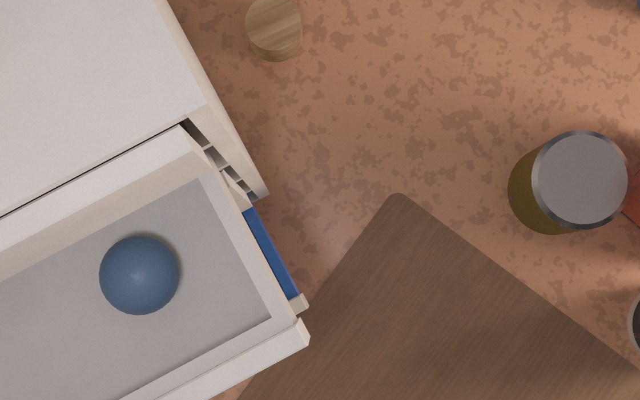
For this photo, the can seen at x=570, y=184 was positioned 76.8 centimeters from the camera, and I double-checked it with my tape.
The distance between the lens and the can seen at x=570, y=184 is 76.8 centimeters.
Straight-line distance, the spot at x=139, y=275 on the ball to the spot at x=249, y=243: 6.4 centimeters.
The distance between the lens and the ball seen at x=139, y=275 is 54.3 centimeters.
